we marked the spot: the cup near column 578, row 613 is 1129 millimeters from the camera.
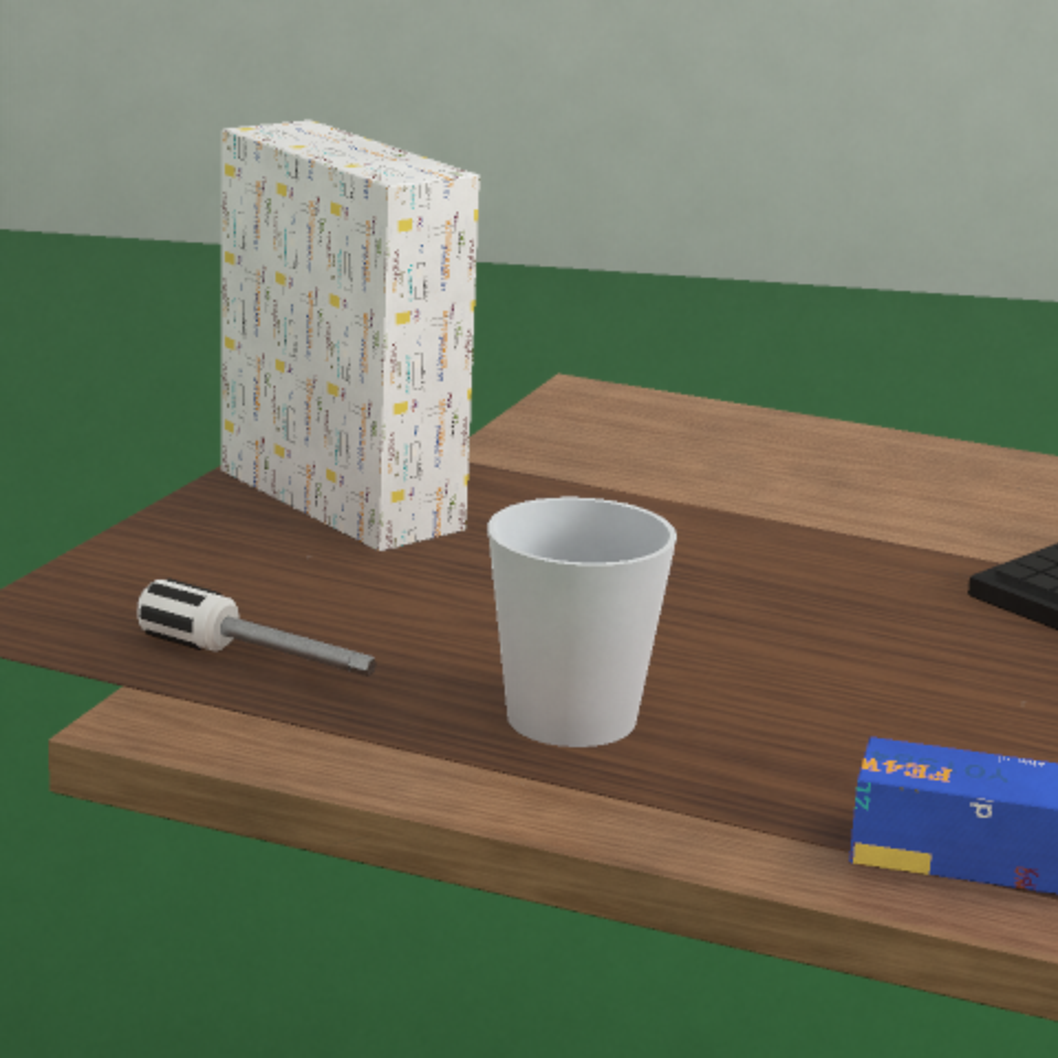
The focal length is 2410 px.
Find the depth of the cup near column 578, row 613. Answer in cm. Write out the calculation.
Depth = 112.9 cm (given)
No estimate is needed, so the answer is 112.9 cm.
